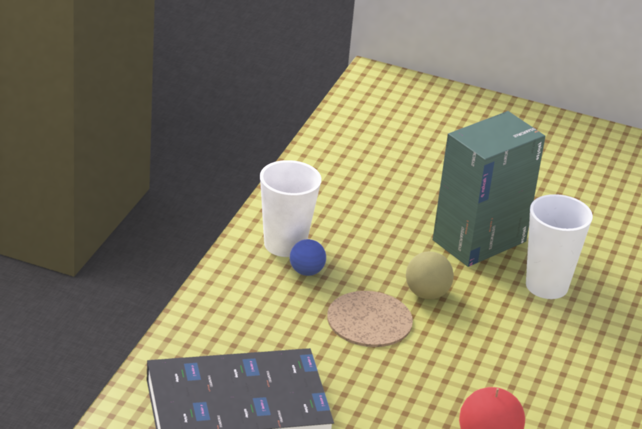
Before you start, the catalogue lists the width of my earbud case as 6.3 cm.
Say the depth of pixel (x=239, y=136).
Its depth is about 375 cm.
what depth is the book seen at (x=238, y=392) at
The depth is 180 cm.
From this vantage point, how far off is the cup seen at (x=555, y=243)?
Somewhere near 197 cm.
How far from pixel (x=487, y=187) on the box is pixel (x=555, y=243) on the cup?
Looks like 10 cm.
